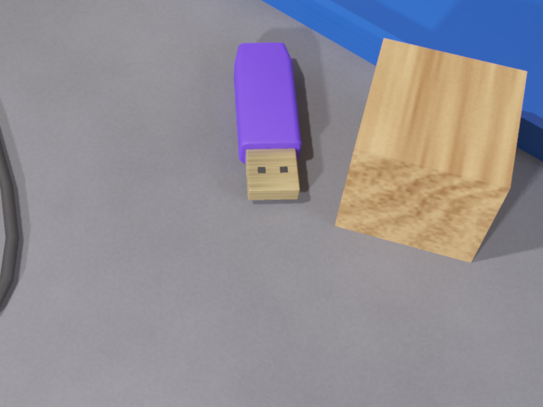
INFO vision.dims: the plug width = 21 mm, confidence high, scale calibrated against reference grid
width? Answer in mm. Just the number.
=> 21
